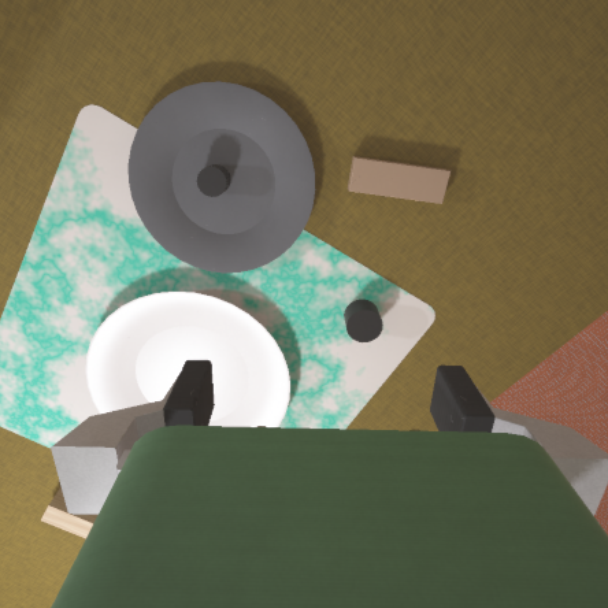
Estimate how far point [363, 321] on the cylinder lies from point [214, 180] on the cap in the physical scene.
20.9 centimeters.
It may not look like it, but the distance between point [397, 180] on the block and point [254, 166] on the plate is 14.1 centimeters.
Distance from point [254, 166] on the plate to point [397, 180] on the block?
14.1 centimeters.
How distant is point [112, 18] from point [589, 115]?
44.8 centimeters.
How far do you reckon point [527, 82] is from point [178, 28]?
32.3 centimeters.
